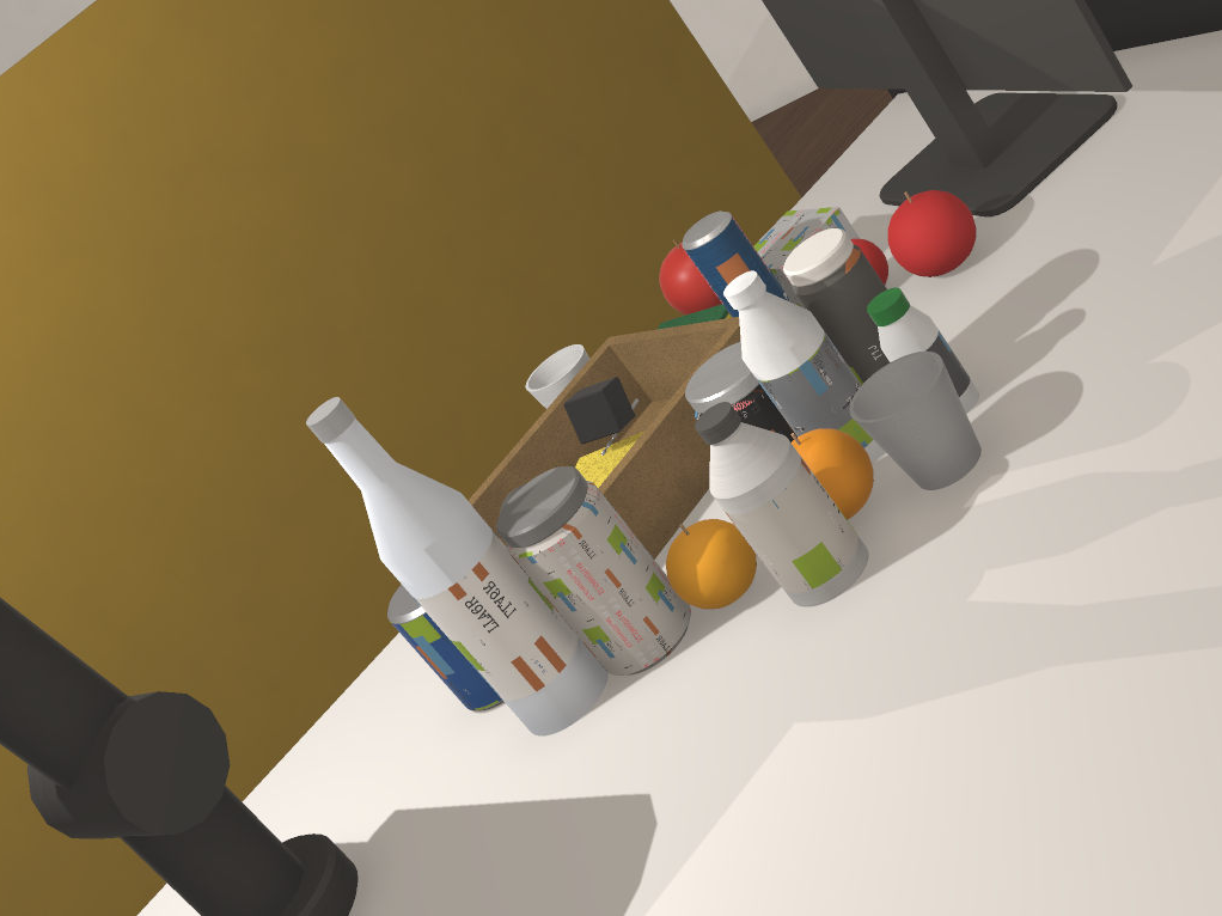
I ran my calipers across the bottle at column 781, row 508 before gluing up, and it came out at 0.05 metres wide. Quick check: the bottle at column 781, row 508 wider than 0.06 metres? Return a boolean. False
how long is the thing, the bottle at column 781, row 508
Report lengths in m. 0.13 metres
